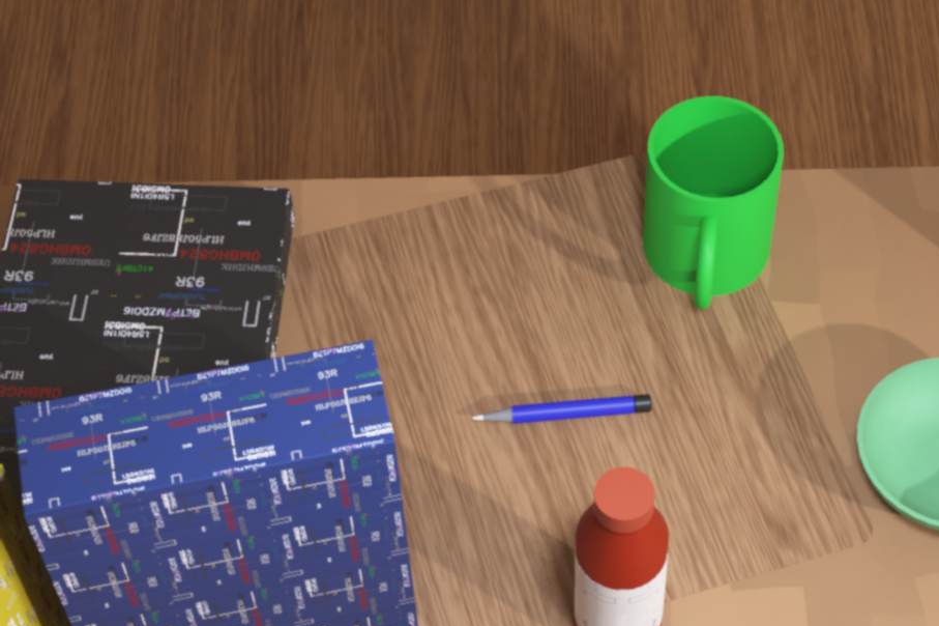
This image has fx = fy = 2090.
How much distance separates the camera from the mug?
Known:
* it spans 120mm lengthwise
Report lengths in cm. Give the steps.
Real size ~ 12.0 cm, as given
Endpoints: (694, 304), (722, 97)
Apparent size = sqrt((722 - 694)**2 + (304 - 97)**2) = 209 px
Depth = focal length * real size / apparent size = 2090 * 12.0 / 209 = 120.0 cm
